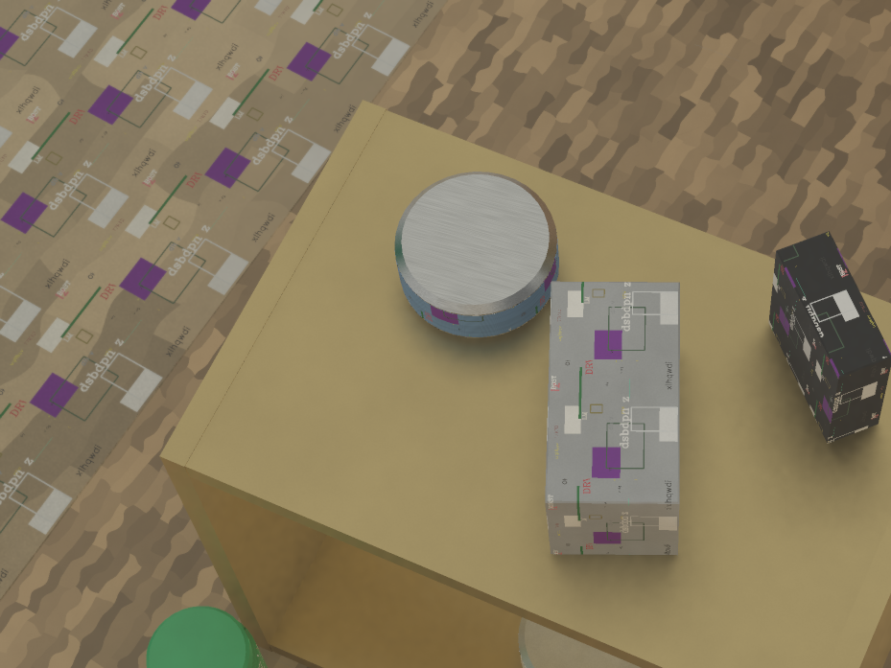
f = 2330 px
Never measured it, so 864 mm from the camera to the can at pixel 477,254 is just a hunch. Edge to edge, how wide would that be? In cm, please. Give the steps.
Depth ≈ 120.7 cm
Edges: (397, 266), (557, 243)
Apparent size = √((557 − 397)² + (266 − 243)²) = 162 px
True size = depth × apparent size ÷ focal length = 120.7 × 162 ÷ 2330 = 8.4 cm
